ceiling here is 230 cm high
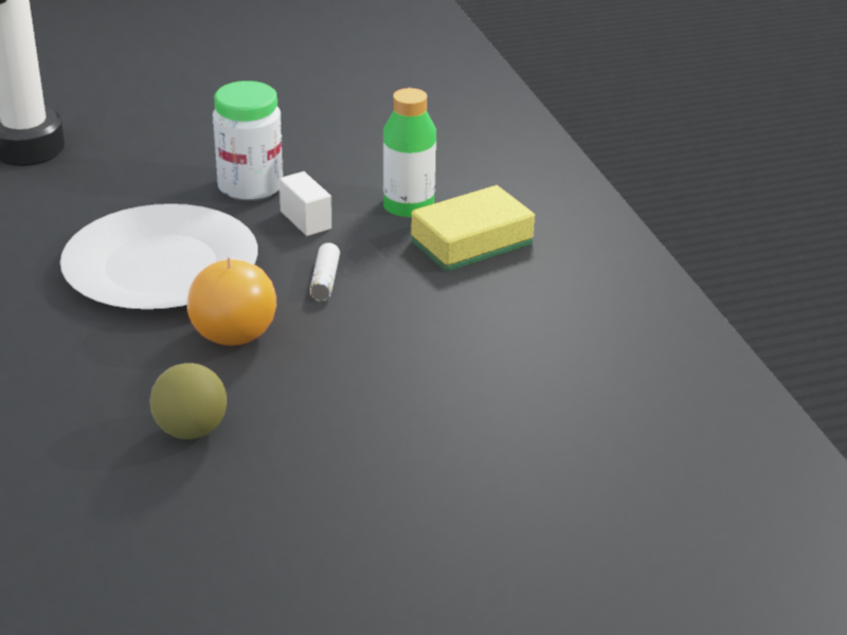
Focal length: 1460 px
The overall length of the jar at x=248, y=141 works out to 11.1 cm.
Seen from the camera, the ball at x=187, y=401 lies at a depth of 106.3 cm.
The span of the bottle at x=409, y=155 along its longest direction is 12 cm.
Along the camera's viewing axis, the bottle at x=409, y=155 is 133.4 cm out.
